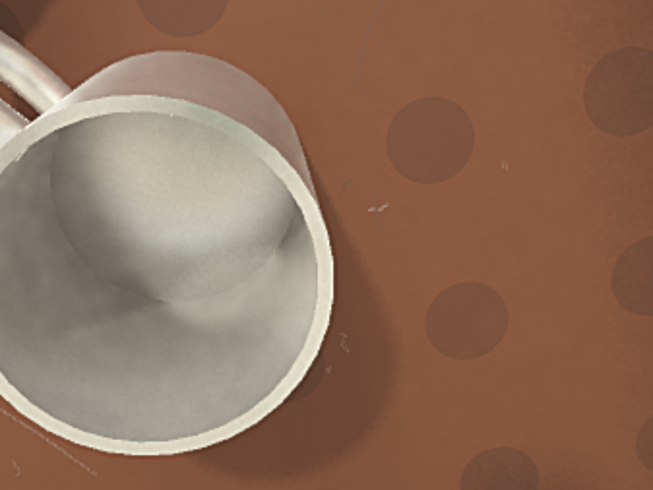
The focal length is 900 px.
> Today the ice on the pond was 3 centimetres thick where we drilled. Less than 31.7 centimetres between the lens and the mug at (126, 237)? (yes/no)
yes
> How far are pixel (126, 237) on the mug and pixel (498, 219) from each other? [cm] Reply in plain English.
The distance from pixel (126, 237) on the mug to pixel (498, 219) is 10.6 centimetres.
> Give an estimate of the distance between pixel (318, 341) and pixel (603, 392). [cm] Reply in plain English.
The direct distance between pixel (318, 341) and pixel (603, 392) works out to 13.6 centimetres.
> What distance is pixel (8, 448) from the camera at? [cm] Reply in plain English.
In camera coordinates, pixel (8, 448) has a depth of 26.8 centimetres.
